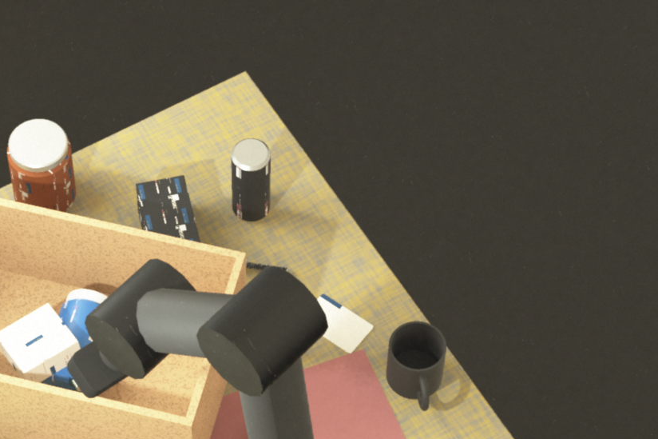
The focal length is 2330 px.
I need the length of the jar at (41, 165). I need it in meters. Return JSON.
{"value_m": 0.12}

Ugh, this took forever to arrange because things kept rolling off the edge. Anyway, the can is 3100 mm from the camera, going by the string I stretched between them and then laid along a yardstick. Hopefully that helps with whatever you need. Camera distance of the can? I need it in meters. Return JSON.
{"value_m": 3.1}

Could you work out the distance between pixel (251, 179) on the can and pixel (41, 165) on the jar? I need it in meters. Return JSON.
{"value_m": 0.28}

